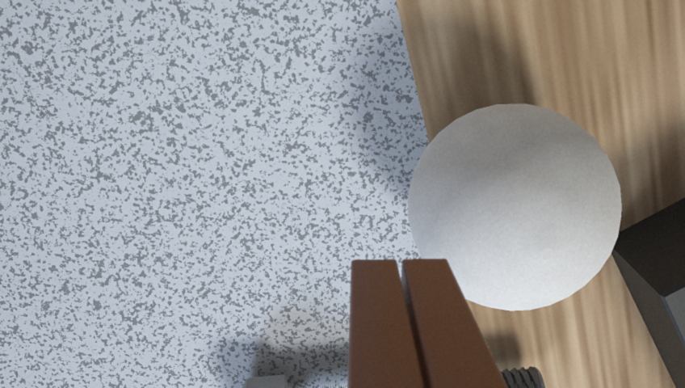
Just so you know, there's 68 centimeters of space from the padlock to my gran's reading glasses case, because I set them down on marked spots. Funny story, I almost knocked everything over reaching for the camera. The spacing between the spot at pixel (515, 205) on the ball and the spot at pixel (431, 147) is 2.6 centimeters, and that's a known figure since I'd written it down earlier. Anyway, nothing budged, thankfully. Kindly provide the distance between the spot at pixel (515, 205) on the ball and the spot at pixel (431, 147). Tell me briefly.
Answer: Straight line: 2.6 centimeters.
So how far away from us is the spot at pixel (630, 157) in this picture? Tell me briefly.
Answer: Depth: 16.9 centimeters.
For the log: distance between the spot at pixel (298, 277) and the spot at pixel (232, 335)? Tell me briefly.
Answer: Straight line: 2.6 centimeters.
